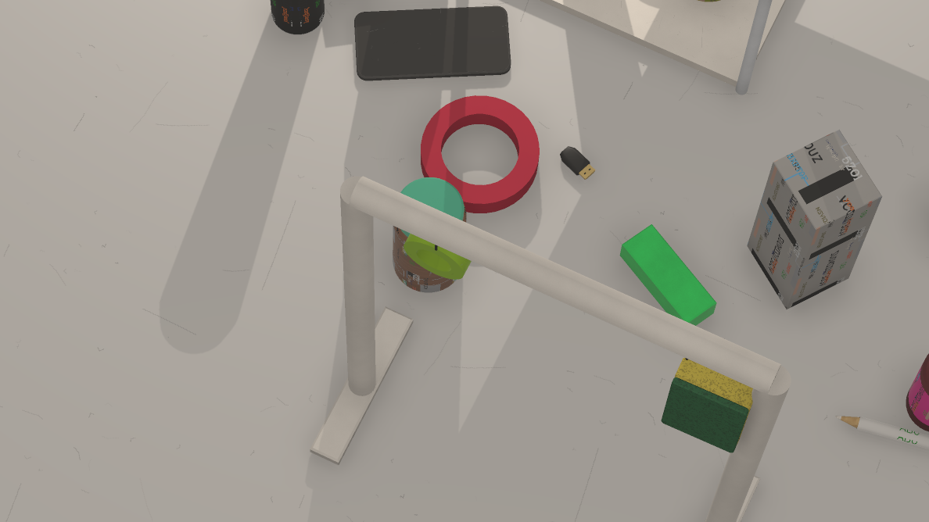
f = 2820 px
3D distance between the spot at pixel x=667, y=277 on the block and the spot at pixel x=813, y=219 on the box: 0.21 m
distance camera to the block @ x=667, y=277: 2.68 m
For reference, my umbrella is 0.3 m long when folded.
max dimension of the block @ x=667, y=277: 0.1 m
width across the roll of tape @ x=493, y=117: 0.12 m
